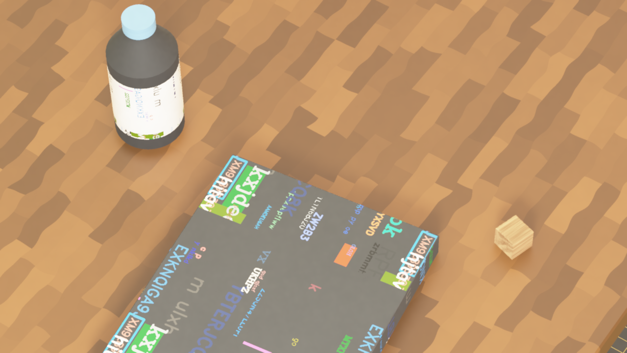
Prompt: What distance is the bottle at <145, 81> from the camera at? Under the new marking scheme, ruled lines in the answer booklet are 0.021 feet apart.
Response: approx. 6.6 feet

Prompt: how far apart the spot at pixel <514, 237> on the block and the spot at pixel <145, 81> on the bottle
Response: approx. 1.2 feet

